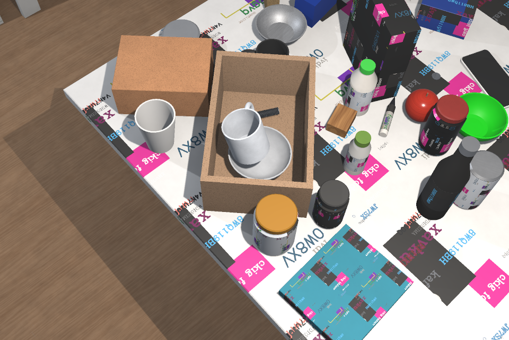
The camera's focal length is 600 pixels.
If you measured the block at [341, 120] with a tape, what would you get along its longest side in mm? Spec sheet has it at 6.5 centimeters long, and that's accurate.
65 mm
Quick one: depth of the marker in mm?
approx. 1291 mm
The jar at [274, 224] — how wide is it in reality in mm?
approx. 79 mm
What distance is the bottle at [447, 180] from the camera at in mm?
approx. 1068 mm
